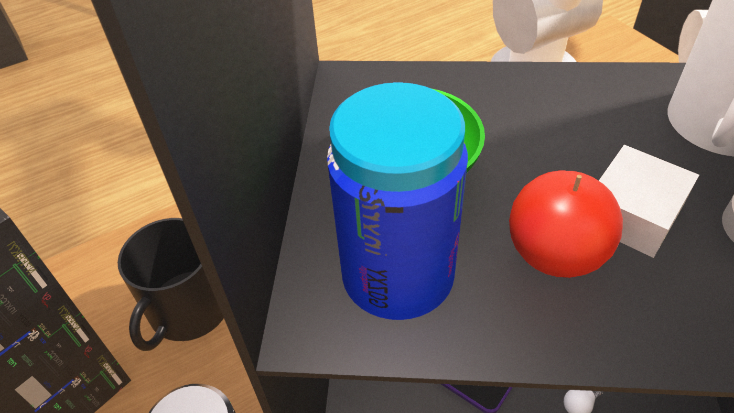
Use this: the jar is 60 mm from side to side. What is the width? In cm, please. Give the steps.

True span ≈ 6.0 cm (given)
There's nothing to calculate: the width is 6.0 cm.
